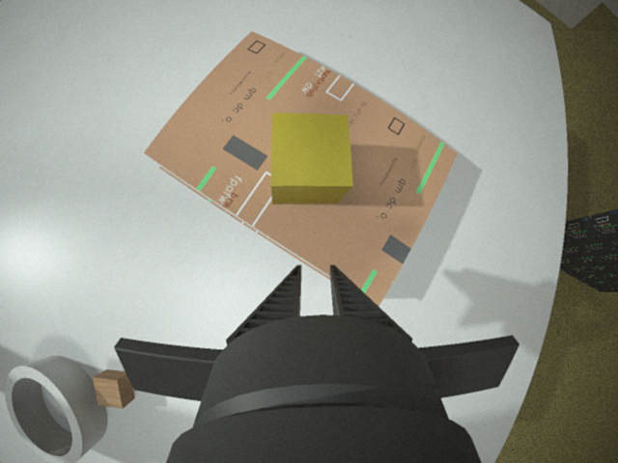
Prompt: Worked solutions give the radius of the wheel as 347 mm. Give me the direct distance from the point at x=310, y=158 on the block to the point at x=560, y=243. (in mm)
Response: 316

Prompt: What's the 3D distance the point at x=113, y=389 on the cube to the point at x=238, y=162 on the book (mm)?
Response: 207

